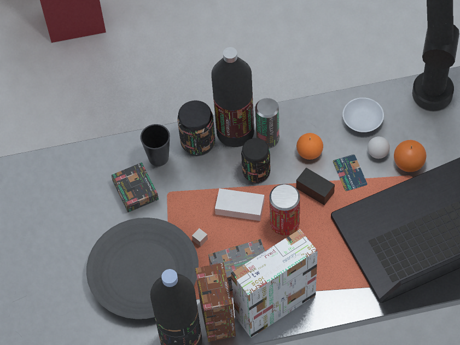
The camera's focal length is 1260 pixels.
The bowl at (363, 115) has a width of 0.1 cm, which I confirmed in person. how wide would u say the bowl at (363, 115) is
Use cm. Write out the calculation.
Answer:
0.1 cm can't be right, so I'll go by the picture.
Distance from the camera ≈ 293.2 cm
Edge pixels: (342, 114), (383, 114)
Size in pixels = 383 - 342 = 41 px
Real size = distance from the camera · size in pixels / focal length = 293.2 · 41 / 1260 = 9.5 cm
